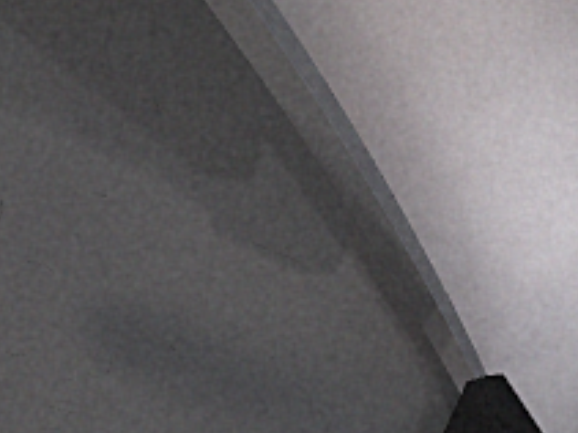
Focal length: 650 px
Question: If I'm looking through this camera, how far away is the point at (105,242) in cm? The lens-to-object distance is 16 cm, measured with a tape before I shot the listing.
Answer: 16

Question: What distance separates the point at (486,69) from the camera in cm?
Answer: 15

